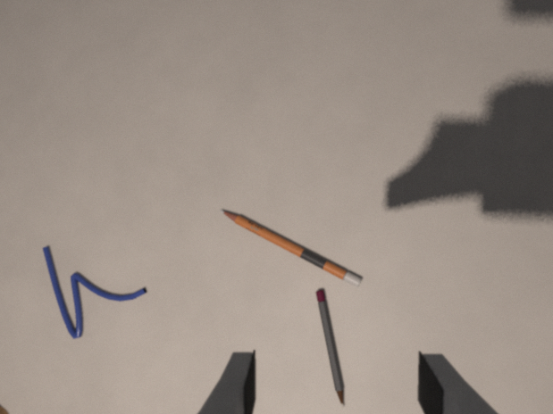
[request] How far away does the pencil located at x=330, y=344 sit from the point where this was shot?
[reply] I'd estimate 0.351 meters.
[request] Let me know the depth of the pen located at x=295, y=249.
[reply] The camera is 0.367 meters from the pen located at x=295, y=249.
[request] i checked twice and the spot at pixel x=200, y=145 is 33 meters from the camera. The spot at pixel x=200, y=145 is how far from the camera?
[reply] That 33 meters doesn't fit this picture. I'd estimate 0.414 meters.
